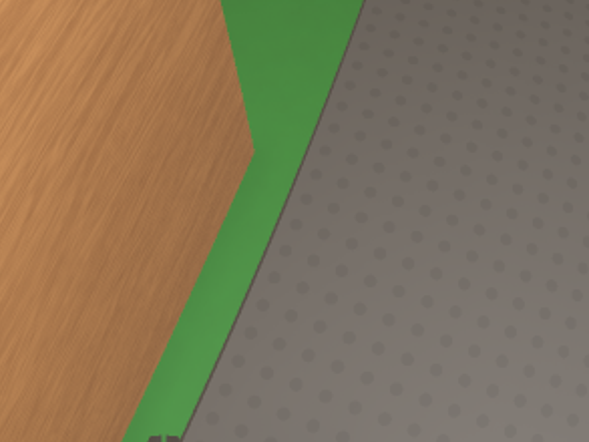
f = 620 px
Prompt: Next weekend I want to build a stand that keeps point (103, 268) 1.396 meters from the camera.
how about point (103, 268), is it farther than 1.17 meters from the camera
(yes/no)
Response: no

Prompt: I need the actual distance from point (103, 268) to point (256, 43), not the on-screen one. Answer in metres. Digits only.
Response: 0.844

